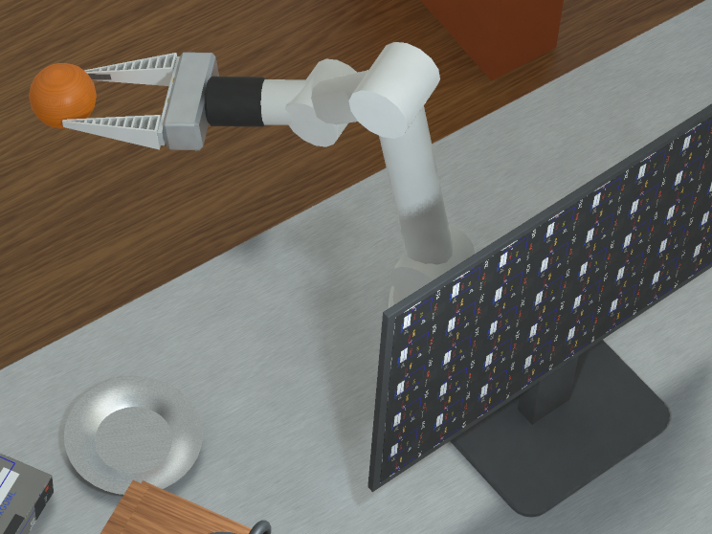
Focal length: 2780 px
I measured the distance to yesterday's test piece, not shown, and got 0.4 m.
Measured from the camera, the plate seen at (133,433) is 3 m away.
